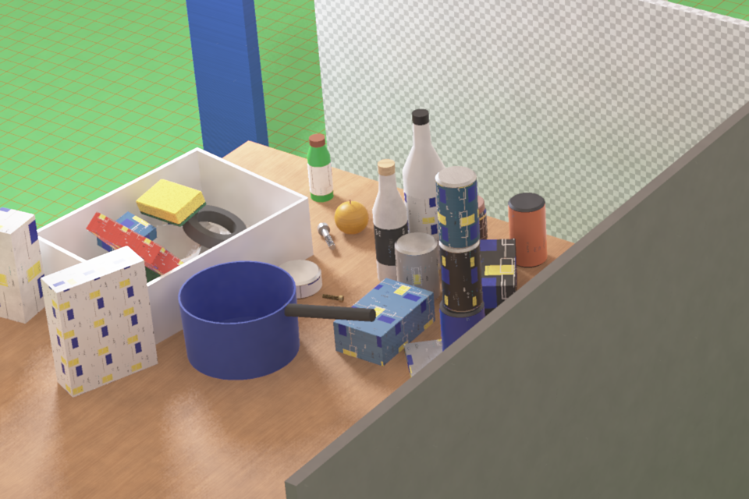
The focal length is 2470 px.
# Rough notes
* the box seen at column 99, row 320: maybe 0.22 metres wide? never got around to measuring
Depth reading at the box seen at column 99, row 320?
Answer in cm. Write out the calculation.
Physical size ≈ 17.2 cm
Edge pixels: (49, 330), (150, 313)
Size in pixels = sqrt((150 - 49)^2 + (330 - 313)^2) = 102 px
Depth = focal length * physical size / size in pixels = 2470 * 17.2 / 102 = 416.5 cm
